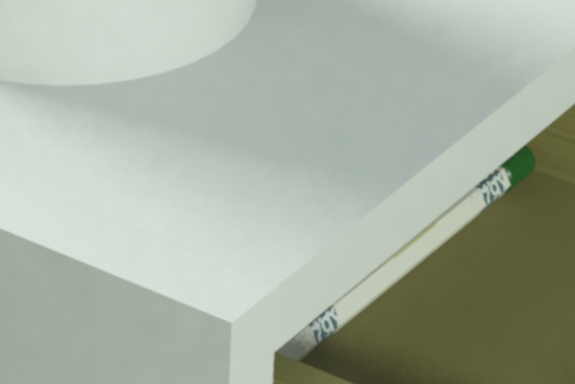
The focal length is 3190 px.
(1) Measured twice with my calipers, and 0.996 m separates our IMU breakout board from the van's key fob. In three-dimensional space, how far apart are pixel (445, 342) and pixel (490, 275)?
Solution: Roughly 0.032 m
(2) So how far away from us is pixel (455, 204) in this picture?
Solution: Roughly 0.794 m
